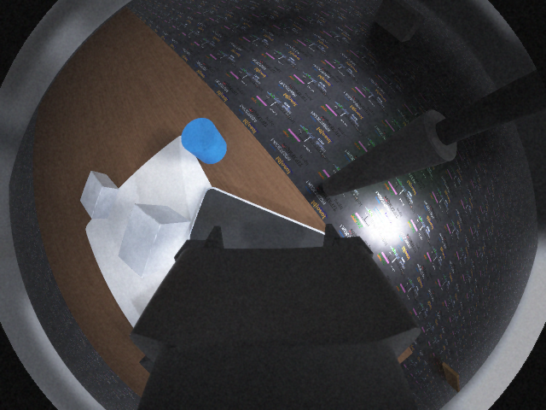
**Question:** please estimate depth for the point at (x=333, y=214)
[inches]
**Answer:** It's roughly 32.8 inches from the lens.

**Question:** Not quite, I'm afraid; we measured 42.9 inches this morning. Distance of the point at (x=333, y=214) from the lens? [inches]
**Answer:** 42.9 inches.

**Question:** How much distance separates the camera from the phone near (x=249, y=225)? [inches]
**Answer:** It's 10.2 inches away.

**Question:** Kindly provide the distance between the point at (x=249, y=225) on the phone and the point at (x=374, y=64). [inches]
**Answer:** 71.9 inches

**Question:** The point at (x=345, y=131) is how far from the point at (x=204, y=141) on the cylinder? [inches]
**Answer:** Straight line: 45.2 inches.

